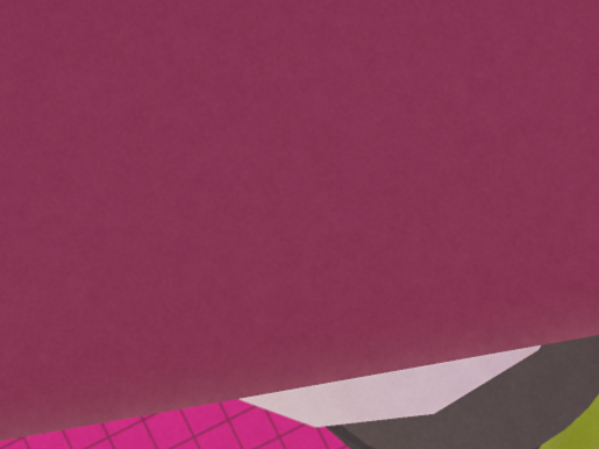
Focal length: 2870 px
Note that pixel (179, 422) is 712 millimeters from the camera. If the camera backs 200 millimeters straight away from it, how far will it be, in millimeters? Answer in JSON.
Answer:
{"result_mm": 912}
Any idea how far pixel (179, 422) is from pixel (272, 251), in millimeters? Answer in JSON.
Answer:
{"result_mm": 452}
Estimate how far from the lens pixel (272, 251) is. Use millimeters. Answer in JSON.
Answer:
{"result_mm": 264}
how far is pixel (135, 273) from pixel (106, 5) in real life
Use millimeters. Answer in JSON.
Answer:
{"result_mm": 26}
